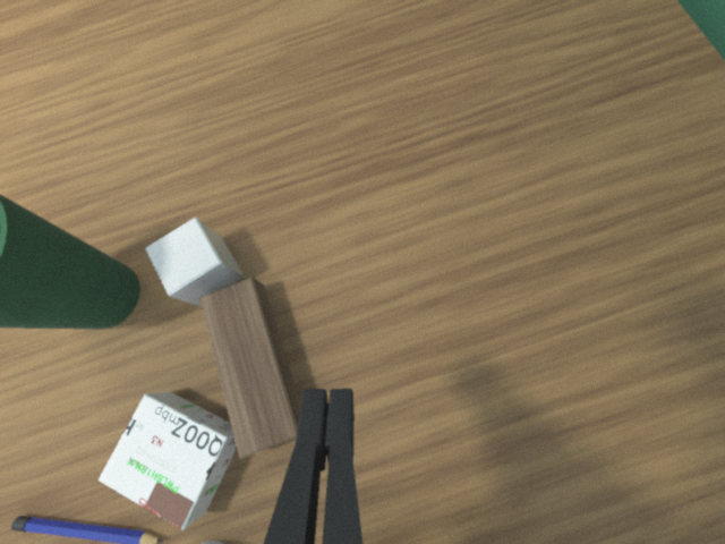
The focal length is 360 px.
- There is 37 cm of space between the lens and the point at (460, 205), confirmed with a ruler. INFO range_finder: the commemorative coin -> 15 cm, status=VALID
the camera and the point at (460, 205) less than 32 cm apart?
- no
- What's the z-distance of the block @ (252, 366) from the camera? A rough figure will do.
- around 31 cm
